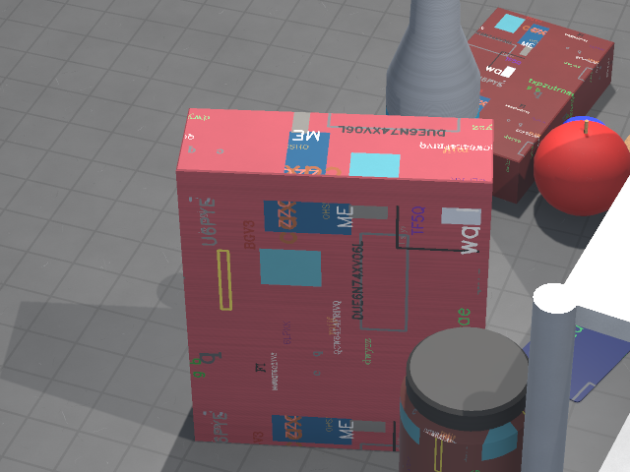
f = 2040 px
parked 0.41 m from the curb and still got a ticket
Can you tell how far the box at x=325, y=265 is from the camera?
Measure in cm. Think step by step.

Real size ≈ 17.1 cm
Endpoints: (183, 275), (486, 286)
Size in pixels = √((486 - 183)² + (286 - 275)²) = 303 px
Depth = focal length · real size / size in pixels = 2040 · 17.1 / 303 = 115.1 cm
